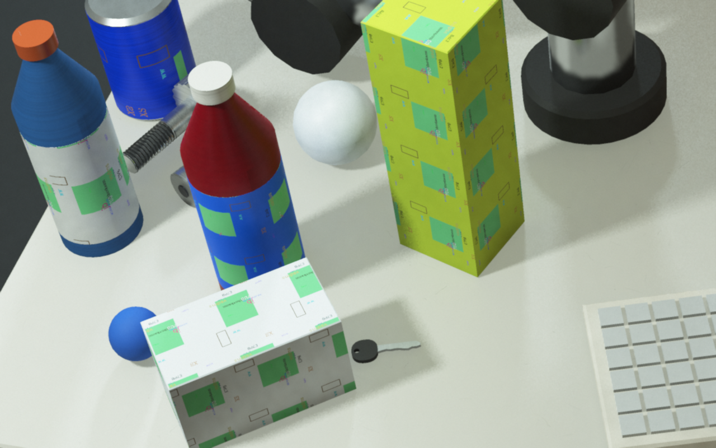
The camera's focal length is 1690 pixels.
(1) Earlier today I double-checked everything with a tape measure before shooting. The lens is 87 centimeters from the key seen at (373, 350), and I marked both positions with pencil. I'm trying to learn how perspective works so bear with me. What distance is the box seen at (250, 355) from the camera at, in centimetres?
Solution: 81
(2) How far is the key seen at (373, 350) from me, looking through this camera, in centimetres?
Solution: 87
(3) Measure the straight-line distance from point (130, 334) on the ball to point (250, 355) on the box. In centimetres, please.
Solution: 9
